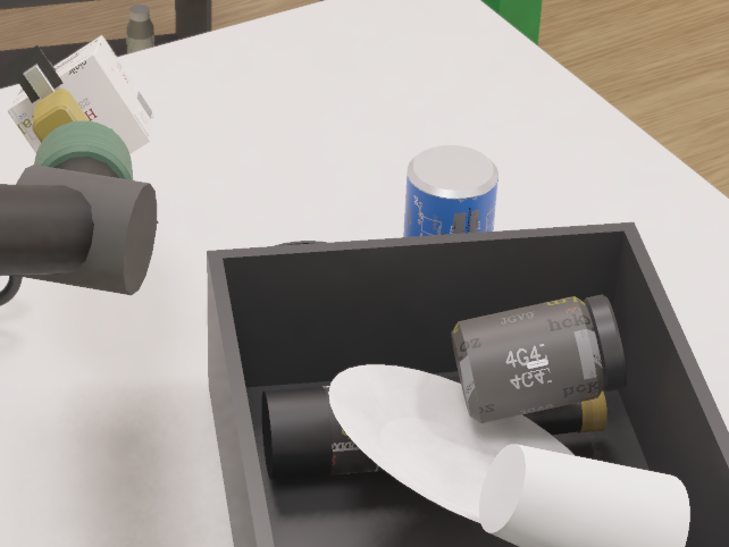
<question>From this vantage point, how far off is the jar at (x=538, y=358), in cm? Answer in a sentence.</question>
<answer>That's 132.8 centimetres.</answer>
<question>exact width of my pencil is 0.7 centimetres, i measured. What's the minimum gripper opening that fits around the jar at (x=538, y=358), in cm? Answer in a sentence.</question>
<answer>I'd say 6.7 centimetres.</answer>
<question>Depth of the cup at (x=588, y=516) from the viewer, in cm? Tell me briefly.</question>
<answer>About 118.6 centimetres.</answer>
